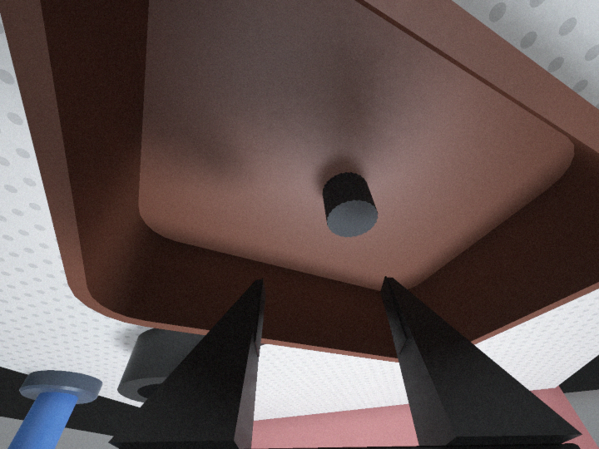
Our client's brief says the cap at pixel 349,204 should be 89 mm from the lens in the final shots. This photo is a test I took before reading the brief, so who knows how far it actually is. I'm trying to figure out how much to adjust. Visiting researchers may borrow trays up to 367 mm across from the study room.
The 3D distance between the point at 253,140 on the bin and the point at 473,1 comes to 102 mm.
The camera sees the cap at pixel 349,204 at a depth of 131 mm.
